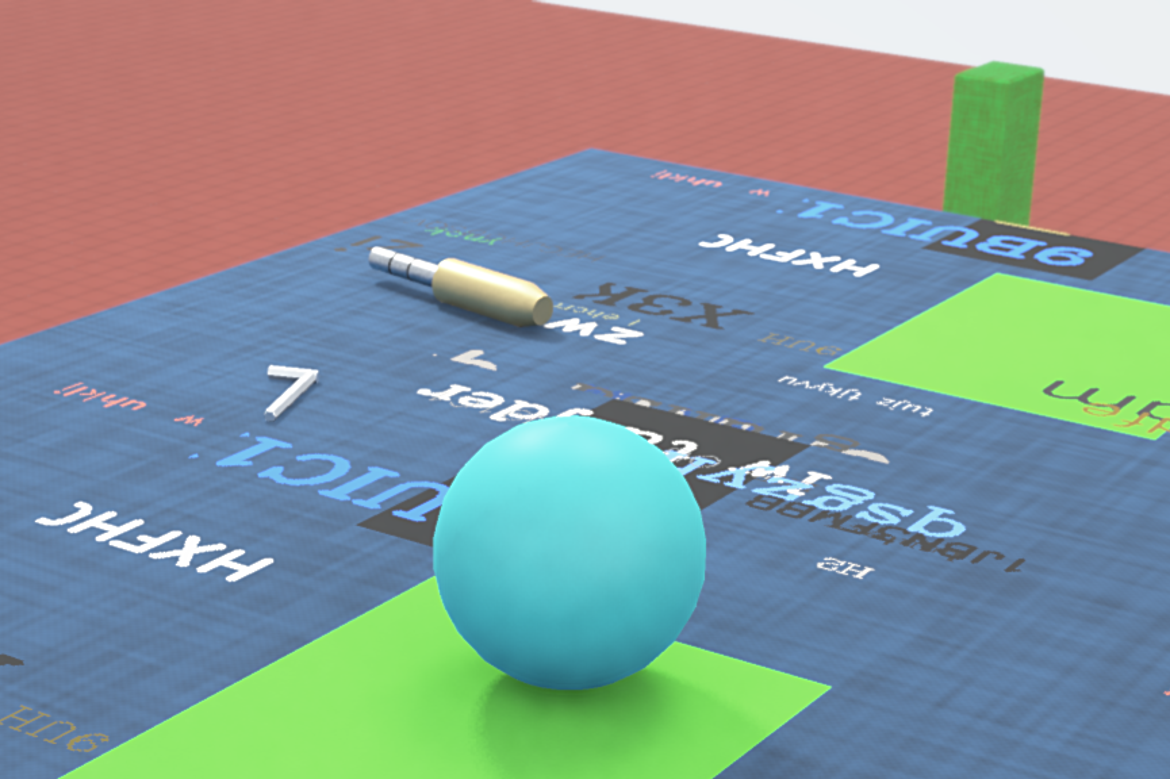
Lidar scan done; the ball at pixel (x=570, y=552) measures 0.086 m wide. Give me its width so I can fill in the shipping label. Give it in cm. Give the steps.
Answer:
Actual span = 8.6 cm (from the question)
No estimate is needed, so the answer is 8.6 cm.
